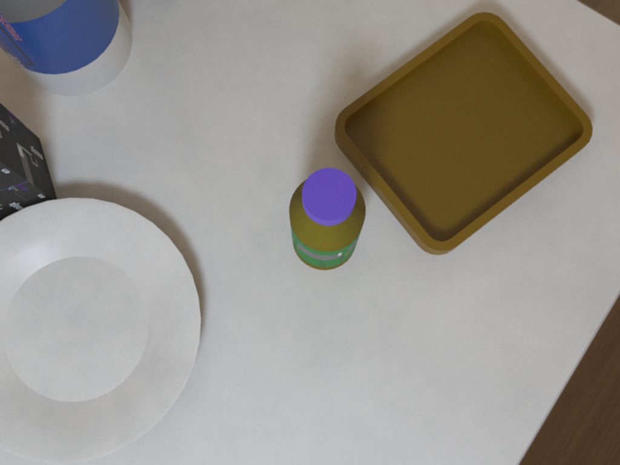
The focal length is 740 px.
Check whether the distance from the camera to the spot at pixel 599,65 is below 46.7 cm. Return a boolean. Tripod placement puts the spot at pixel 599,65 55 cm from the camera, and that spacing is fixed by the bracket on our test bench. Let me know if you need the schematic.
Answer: false
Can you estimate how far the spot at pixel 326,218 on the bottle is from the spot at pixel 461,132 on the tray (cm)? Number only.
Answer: 18.4
